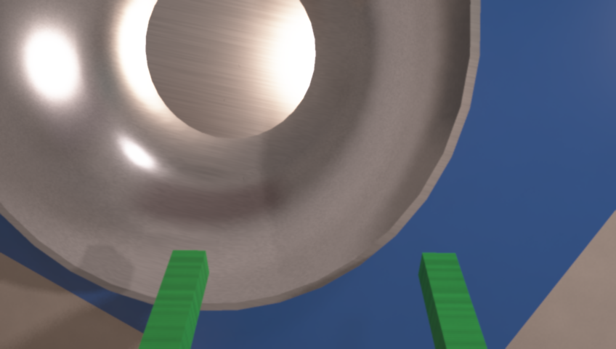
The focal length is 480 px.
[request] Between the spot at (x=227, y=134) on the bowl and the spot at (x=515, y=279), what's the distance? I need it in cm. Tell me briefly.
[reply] It's about 15.4cm.
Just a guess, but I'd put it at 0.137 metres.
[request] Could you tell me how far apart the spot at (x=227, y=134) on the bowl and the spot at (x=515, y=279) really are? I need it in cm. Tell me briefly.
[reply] Somewhere around 15.4cm.
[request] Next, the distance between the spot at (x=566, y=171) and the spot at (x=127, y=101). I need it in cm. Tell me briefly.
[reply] Somewhere around 20.3cm.
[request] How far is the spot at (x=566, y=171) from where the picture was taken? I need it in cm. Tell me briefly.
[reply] That's 21.8cm.
